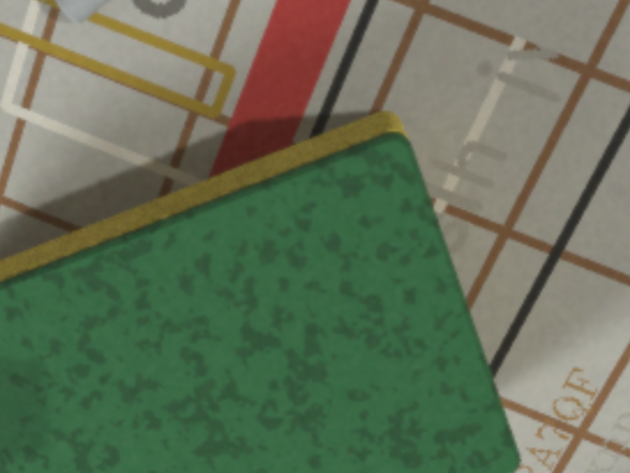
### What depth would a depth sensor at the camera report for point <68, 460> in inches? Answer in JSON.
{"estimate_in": 7.9}

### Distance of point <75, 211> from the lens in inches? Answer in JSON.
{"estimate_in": 8.9}

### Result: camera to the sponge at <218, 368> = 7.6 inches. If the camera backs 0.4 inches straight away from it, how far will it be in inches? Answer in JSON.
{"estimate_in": 8}

